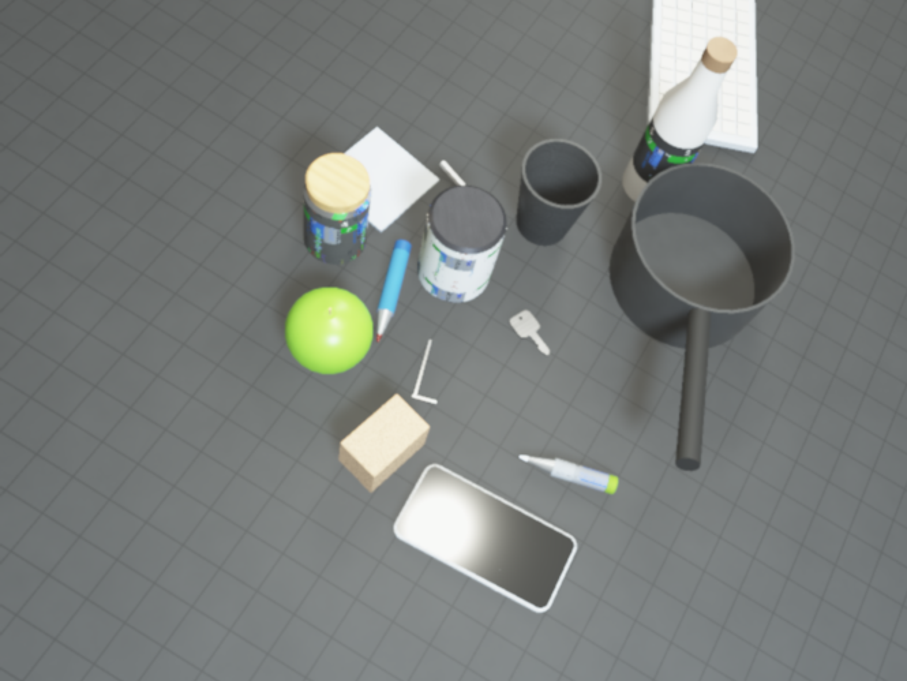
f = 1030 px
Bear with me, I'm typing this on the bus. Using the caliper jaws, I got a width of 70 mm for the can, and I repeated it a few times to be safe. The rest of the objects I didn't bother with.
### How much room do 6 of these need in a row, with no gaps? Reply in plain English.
Going by the figure you gave, it's 420 mm.

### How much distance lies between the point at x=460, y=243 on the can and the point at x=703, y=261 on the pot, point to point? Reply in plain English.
The point at x=460, y=243 on the can and the point at x=703, y=261 on the pot are 302 mm apart.

